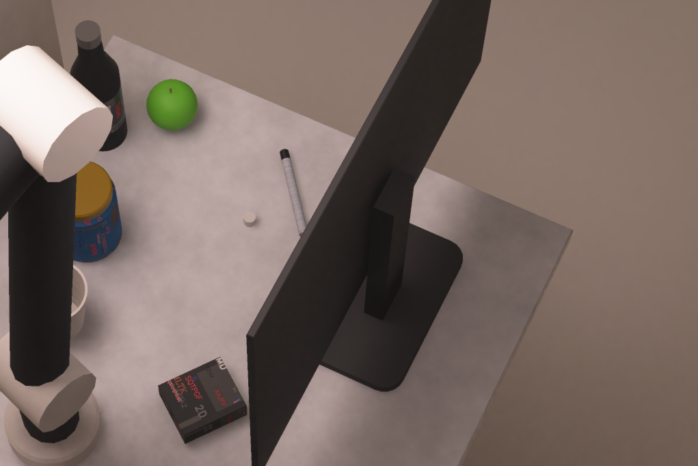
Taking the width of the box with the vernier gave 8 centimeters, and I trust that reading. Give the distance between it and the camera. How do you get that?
True span ~ 8.0 cm (your figure)
Edge pixels: (170, 415), (234, 385)
Span in pixels = sqrt((234 - 170)**2 + (415 - 385)**2) = 71 px
Focal length ~ 1900 px
Distance from the camera = focal length * true span / span in pixels = 1900 * 8.0 / 71 = 214.1 cm
